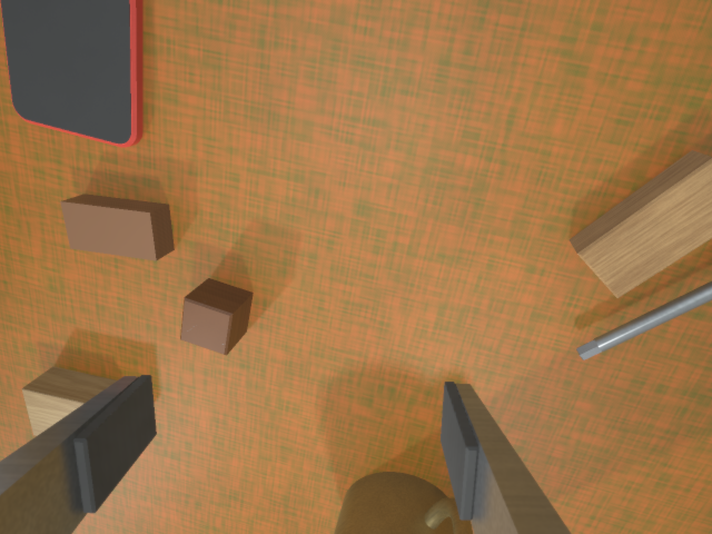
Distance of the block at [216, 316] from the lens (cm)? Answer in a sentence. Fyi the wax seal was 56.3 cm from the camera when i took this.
Along the camera's viewing axis, the block at [216, 316] is 25 cm out.

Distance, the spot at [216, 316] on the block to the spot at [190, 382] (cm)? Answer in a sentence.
As the crow flies, the spot at [216, 316] on the block to the spot at [190, 382] is 8.7 cm.

